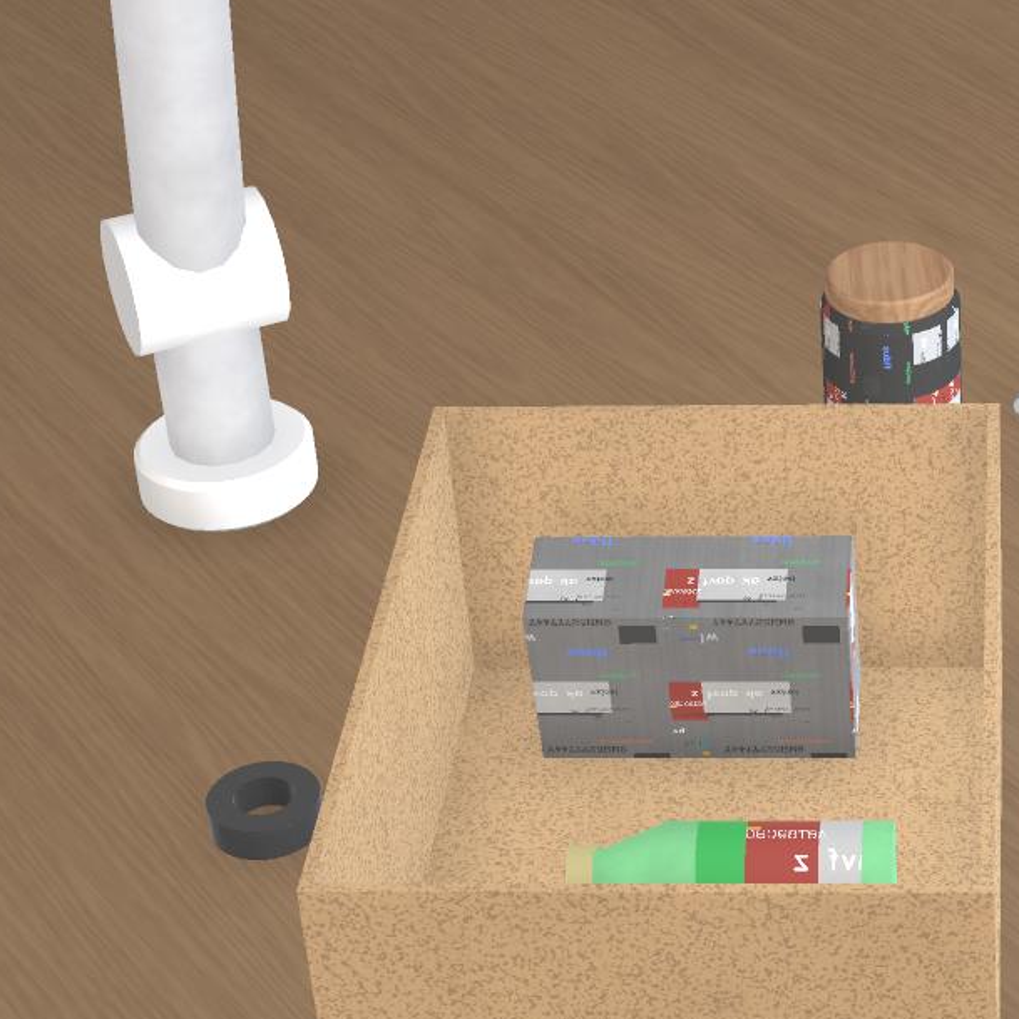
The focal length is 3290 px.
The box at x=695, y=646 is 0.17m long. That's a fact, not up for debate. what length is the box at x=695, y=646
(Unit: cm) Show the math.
Actual span = 17.0 cm (from the question)
So the length is 17.0 cm.
